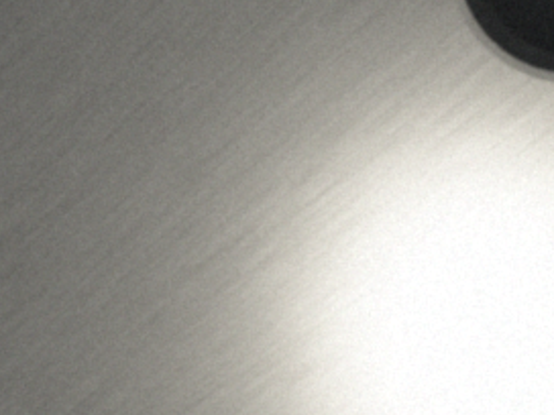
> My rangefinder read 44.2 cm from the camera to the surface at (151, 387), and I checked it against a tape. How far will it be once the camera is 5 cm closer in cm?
39.2
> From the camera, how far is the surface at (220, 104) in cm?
38.8
